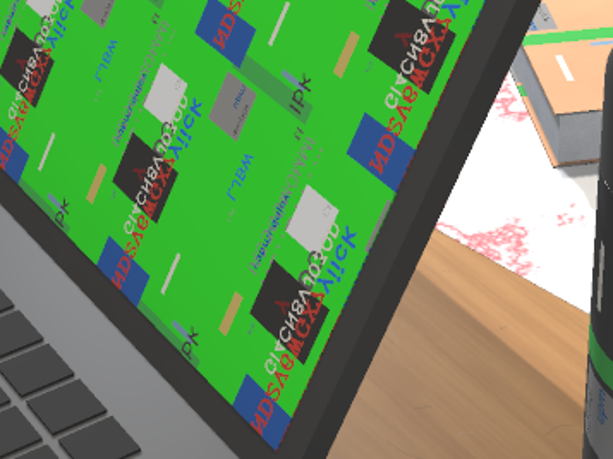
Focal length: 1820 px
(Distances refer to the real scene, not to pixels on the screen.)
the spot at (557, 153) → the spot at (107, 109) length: 0.155 meters
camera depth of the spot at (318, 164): 0.469 meters
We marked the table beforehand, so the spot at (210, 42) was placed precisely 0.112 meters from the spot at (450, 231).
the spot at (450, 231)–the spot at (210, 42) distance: 0.112 meters
